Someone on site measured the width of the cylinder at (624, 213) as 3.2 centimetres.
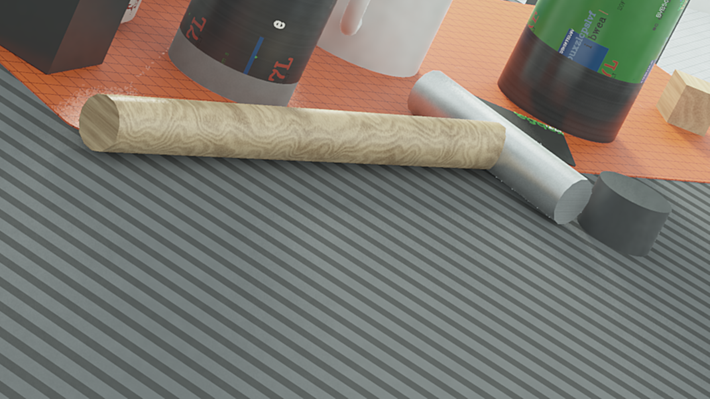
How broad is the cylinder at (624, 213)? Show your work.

Real size ≈ 3.2 cm (as stated)
So the width is 3.2 cm.
